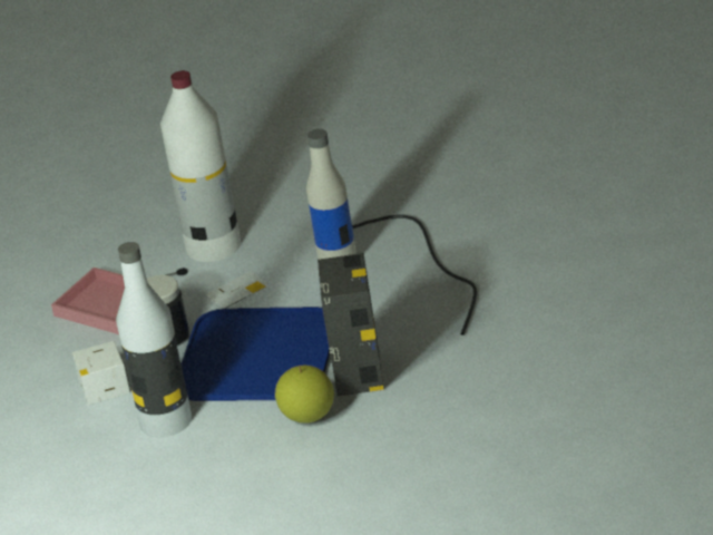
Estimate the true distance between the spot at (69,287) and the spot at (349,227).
It's about 0.45 metres.

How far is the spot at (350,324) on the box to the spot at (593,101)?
Roughly 0.84 metres.

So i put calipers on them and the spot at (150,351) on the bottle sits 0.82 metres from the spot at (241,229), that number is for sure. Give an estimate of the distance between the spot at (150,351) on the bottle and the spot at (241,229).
It comes to 0.82 metres.

